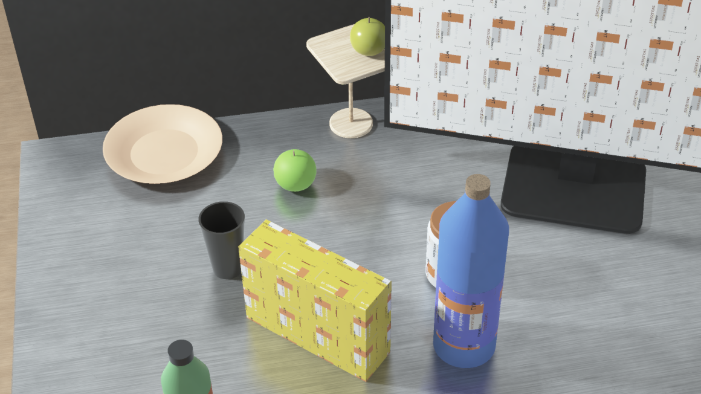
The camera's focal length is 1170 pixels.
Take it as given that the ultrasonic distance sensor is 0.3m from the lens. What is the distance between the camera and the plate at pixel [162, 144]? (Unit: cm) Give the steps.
Physical span ≈ 19.0 cm
Opposite edges: (103, 153), (221, 134)
Span in pixels = √((221 - 103)² + (153 - 134)²) = 120 px
Distance = focal length · physical span / span in pixels = 1170 · 19.0 / 120 = 185.2 cm
